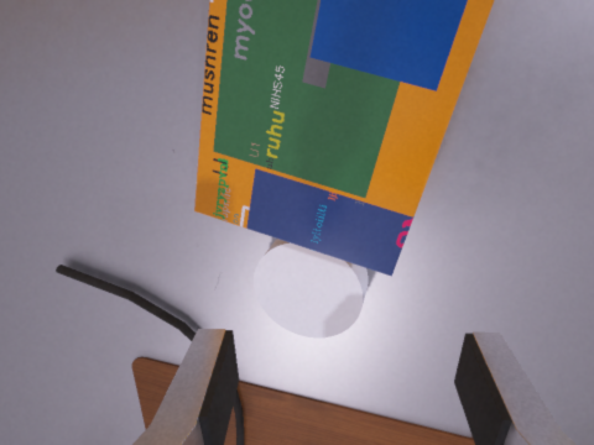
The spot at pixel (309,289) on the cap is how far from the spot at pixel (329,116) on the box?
9.9 cm
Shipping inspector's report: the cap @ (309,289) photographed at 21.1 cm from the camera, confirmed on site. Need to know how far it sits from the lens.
21.1 cm
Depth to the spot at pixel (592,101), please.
15.2 cm
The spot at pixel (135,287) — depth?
27.7 cm
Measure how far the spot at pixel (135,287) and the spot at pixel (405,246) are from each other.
18.3 cm
